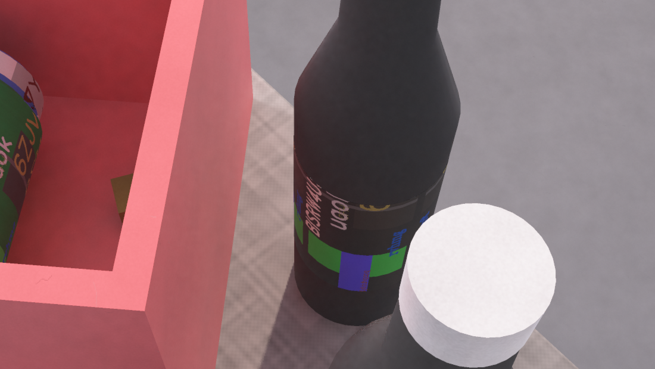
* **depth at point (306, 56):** 158.8 cm.
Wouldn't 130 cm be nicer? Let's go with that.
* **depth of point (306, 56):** 158.8 cm.
